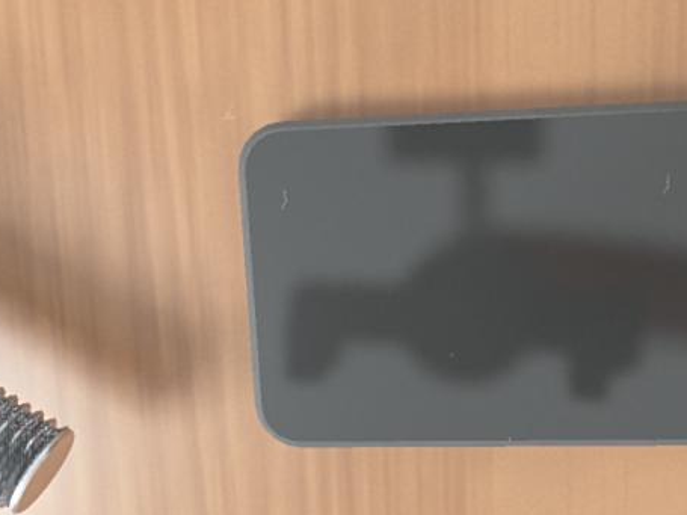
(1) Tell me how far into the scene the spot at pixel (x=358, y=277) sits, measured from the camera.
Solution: 16.8 cm
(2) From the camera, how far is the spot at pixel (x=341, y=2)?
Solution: 16.7 cm
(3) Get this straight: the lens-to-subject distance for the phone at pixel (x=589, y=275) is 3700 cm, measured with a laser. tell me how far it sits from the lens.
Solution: That 3700 cm doesn't fit this picture. I'd estimate 16 cm.
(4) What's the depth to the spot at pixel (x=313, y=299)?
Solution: 17 cm
